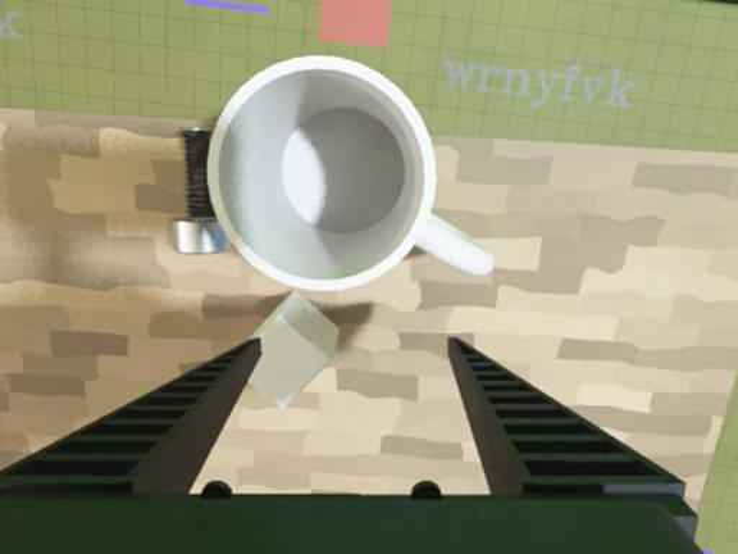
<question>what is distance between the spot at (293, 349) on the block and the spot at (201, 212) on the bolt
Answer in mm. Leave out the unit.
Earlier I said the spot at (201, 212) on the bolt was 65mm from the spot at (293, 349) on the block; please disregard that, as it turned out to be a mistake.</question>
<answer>76</answer>
